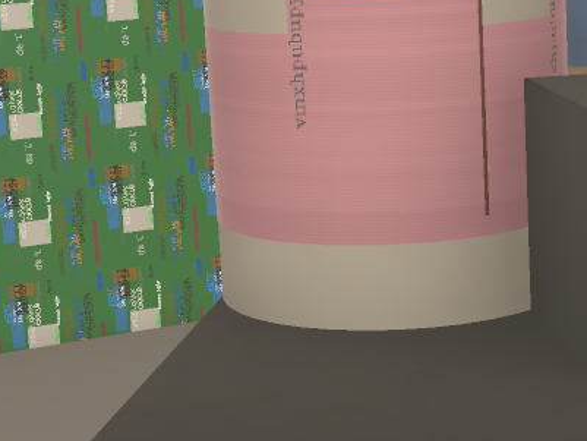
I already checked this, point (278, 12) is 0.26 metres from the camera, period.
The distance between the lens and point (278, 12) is 0.26 metres.
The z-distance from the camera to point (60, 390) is 3.08 metres.
